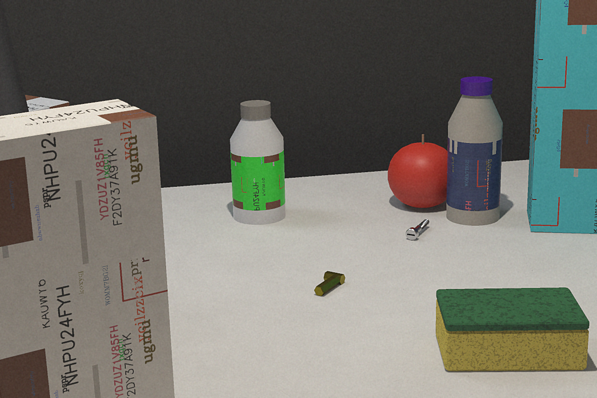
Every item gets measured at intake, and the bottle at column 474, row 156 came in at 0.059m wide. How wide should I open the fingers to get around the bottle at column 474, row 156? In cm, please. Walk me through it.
Physical span = 5.9 cm (as stated)
No estimate is needed, so the answer is 5.9 cm.
